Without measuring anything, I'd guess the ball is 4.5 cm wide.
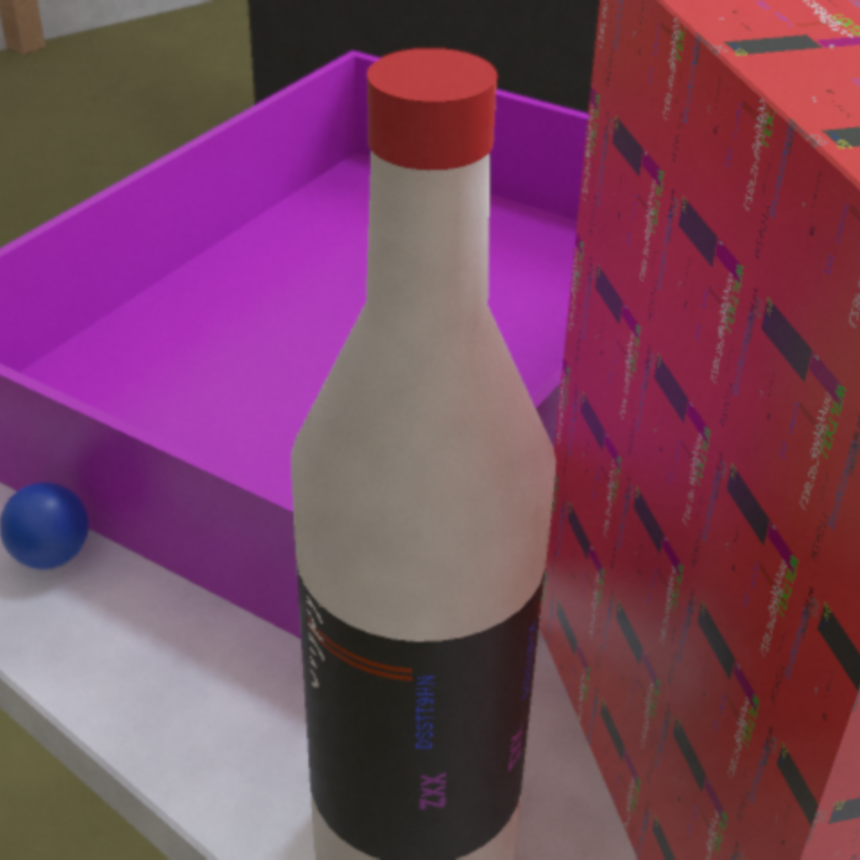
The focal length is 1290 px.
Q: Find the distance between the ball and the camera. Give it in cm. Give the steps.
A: Real size ≈ 3.8 cm
Edge pixels: (12, 557), (74, 495)
Apparent size = sqrt((74 - 12)^2 + (557 - 495)^2) = 88 px
Distance from the camera = focal length * real size / apparent size = 1290 * 3.8 / 88 = 55.7 cm
